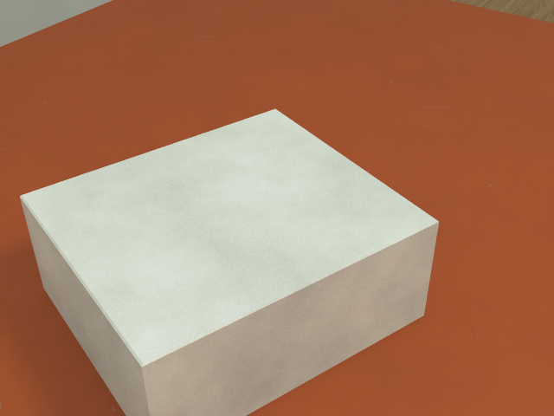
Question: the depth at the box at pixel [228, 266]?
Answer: 27.3 cm

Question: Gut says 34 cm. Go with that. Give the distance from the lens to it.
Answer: 27.3 cm

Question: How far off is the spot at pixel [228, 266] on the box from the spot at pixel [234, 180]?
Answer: 5.7 cm

